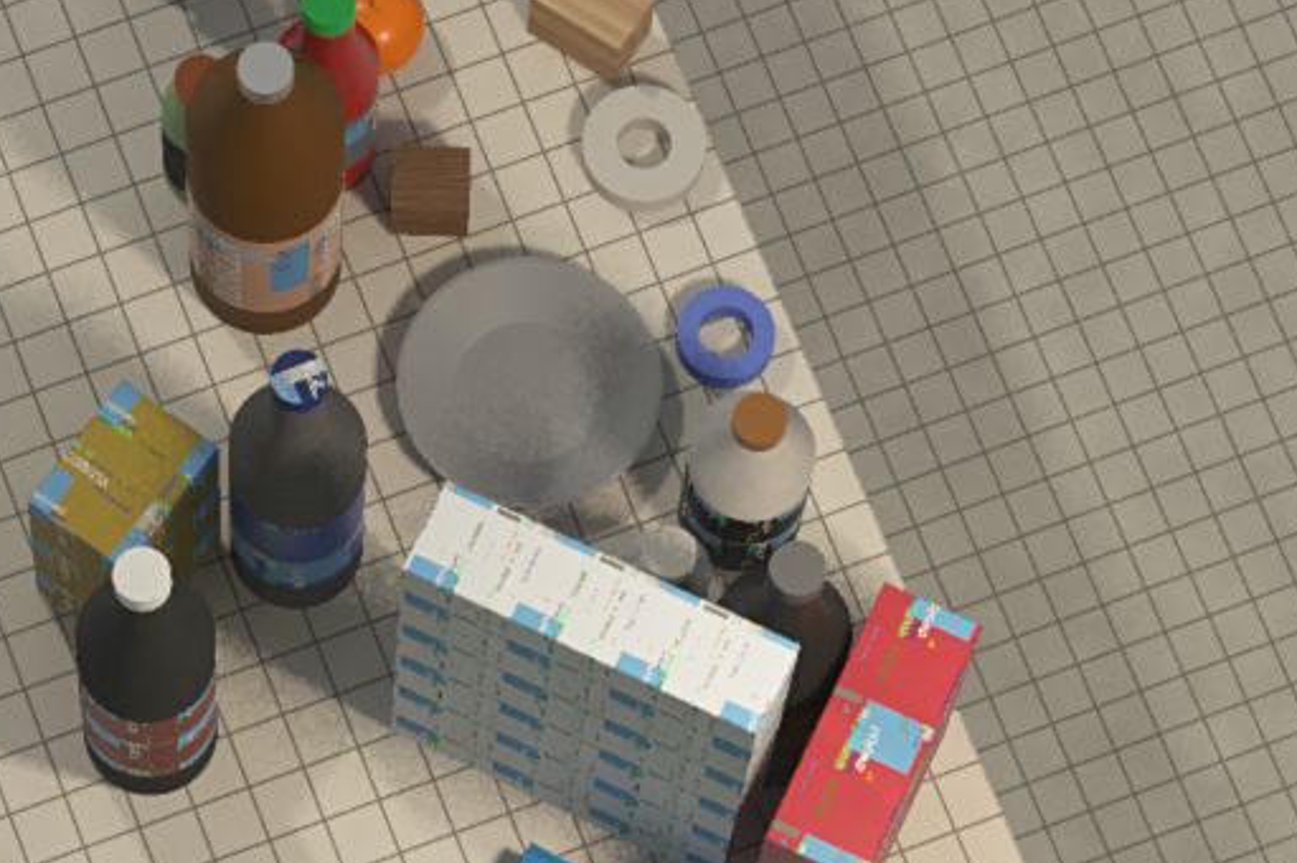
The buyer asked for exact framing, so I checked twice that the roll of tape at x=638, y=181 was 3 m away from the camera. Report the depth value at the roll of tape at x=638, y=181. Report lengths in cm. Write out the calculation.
Depth ≈ 300.0 cm (given)
No estimate is needed, so the answer is 300.0 cm.
